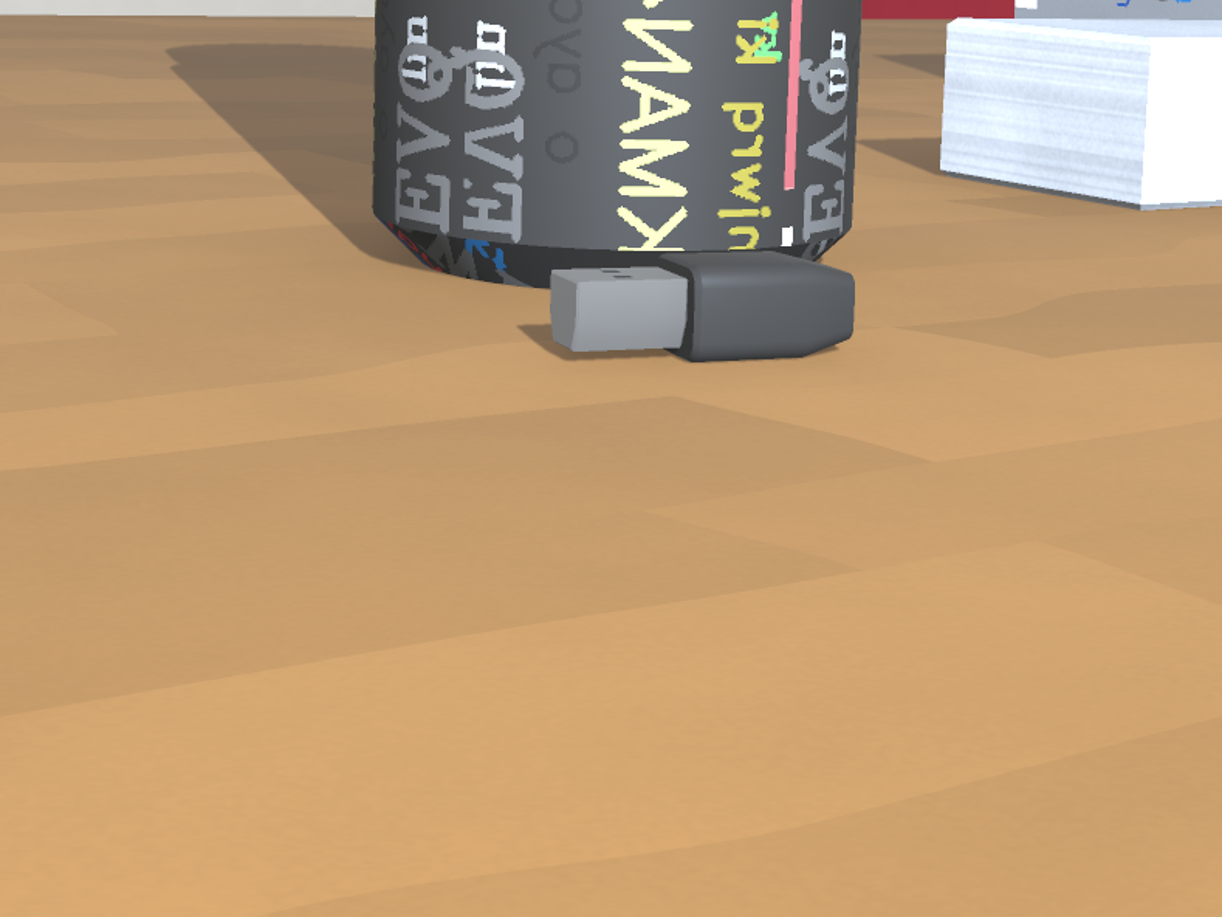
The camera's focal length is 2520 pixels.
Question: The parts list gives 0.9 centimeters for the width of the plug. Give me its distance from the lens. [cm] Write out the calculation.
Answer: Physical span = 0.9 cm (given)
Opposite edges: (701, 252), (703, 361)
Apparent span = sqrt((703 - 701)**2 + (361 - 252)**2) = 109 px
Depth = focal length * physical span / apparent span = 2520 * 0.9 / 109 = 20.8 cm
